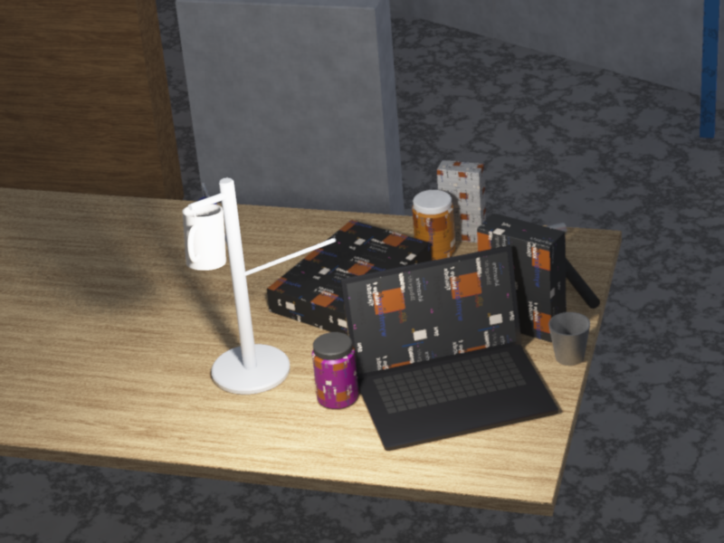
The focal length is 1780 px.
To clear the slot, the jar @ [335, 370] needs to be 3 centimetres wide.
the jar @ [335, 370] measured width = 7 centimetres.
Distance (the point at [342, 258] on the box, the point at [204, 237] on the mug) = 52 centimetres.
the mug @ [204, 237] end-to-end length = 12 centimetres.
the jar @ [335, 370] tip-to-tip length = 14 centimetres.
